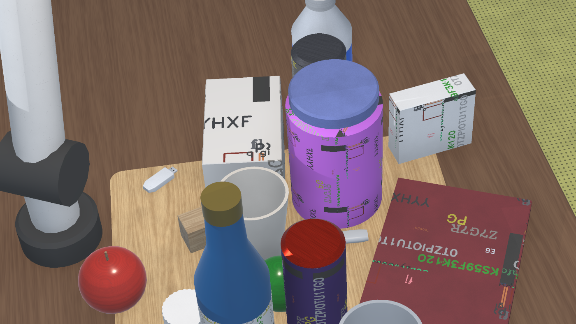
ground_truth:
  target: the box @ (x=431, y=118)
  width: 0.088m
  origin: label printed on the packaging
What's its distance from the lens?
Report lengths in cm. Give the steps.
Physical size = 8.8 cm (given)
Edge pixels: (389, 130), (474, 106)
Size in the image = √((474 − 389)² + (130 − 106)²) = 88 px
Focal length ≈ 1170 px
Distance from the camera = focal length × physical size / size in the image = 1170 × 8.8 / 88 = 117.0 cm
